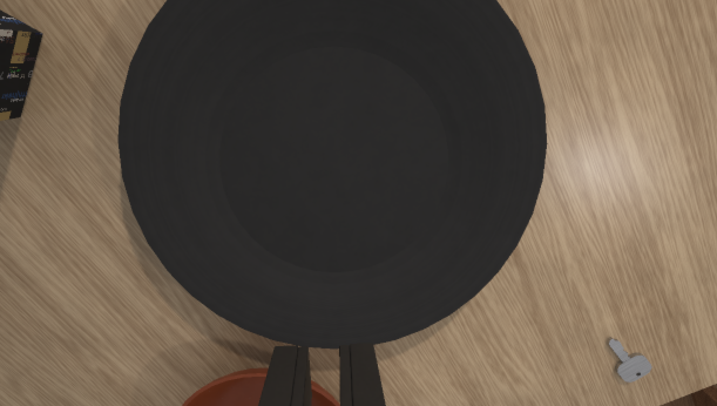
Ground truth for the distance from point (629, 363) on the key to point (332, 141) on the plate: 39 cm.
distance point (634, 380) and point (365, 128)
40 cm
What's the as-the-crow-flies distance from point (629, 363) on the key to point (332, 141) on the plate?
39 cm
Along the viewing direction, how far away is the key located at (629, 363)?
42.8 cm
